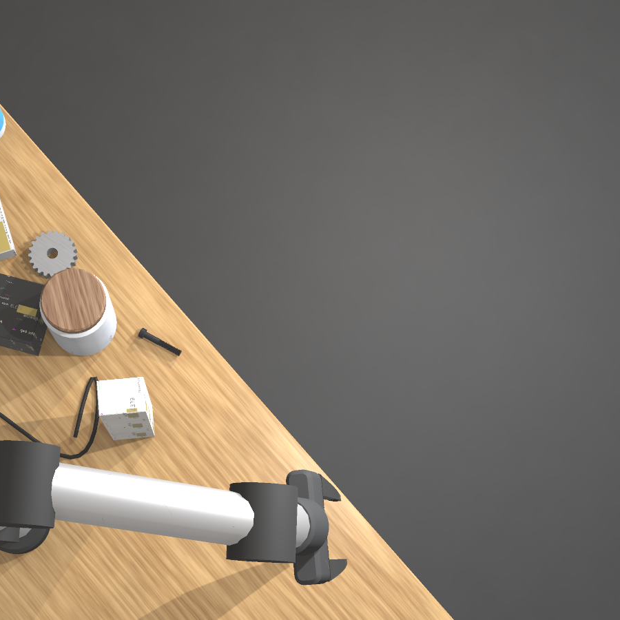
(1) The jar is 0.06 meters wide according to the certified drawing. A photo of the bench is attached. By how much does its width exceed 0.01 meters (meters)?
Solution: That comes to 0.05 meters.
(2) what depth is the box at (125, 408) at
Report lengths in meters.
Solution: The distance from the camera to the box at (125, 408) is 1.01 meters.
